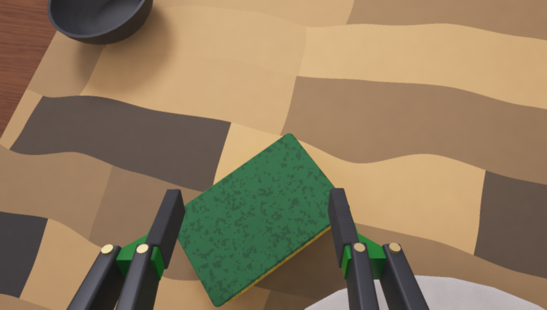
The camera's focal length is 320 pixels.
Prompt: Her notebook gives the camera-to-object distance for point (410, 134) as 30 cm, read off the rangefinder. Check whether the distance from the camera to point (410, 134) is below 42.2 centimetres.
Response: Yes

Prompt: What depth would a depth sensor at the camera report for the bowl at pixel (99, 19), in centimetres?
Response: Depth: 39.9 centimetres.

